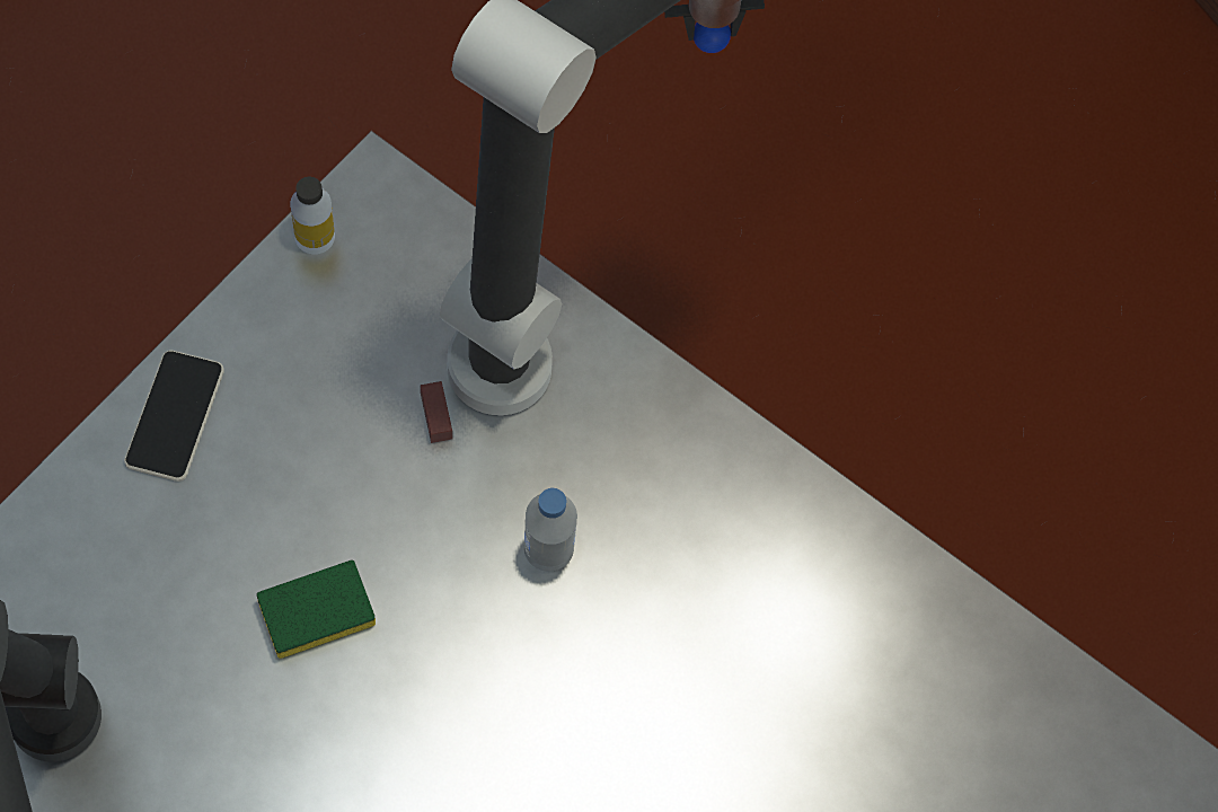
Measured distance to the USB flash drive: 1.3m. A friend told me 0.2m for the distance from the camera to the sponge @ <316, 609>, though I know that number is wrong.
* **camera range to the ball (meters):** 2.7
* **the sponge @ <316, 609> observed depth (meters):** 2.7
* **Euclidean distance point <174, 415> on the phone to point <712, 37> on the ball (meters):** 0.7
